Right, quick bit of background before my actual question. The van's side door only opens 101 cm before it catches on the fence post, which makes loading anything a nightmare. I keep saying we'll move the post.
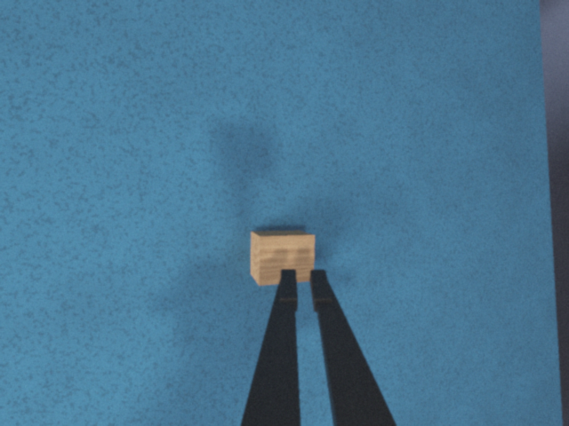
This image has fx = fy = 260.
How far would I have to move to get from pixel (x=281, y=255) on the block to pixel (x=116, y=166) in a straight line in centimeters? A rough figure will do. The Euclidean distance from pixel (x=281, y=255) on the block to pixel (x=116, y=166) measures 11 cm.
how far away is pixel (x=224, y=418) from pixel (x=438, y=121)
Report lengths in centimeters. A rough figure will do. From pixel (x=438, y=121) to pixel (x=224, y=418) it is 28 cm.
